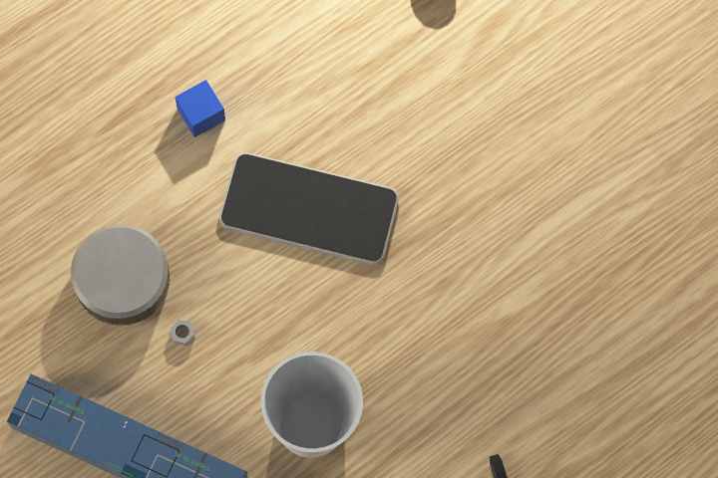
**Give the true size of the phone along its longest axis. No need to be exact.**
approximately 15 cm

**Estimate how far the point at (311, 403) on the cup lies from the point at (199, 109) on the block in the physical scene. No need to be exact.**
approximately 28 cm

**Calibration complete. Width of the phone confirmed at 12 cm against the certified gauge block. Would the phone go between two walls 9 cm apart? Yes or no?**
no

